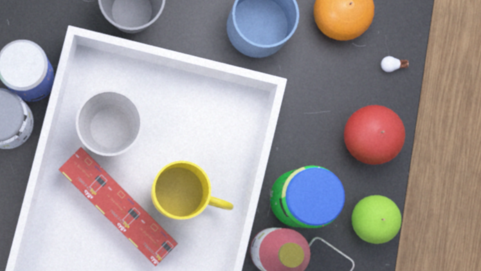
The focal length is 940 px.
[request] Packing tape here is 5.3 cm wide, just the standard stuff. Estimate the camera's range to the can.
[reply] 120.7 cm
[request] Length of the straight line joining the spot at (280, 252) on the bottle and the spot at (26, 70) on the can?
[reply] 39.4 cm
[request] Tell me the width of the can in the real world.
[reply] 6.4 cm
